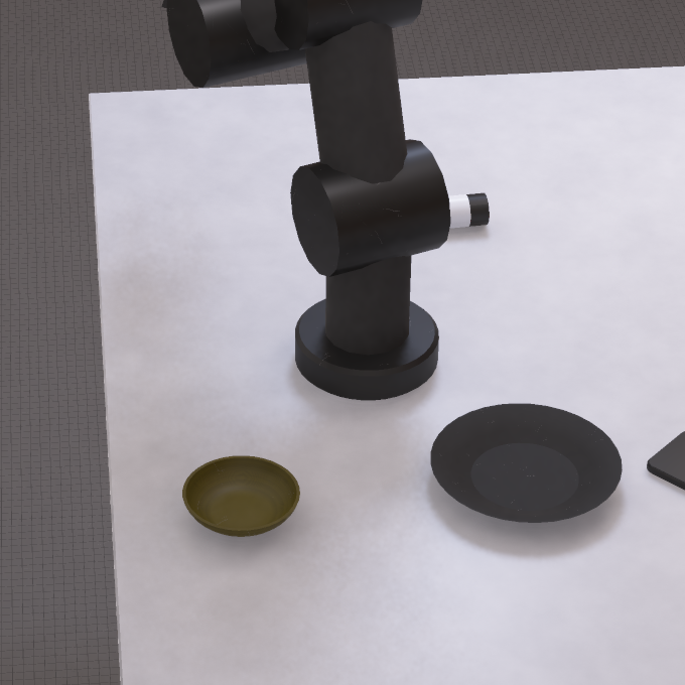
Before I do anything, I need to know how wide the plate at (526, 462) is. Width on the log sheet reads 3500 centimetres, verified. About 17 centimetres, going by the photo. Is 3500 centimetres a typo?
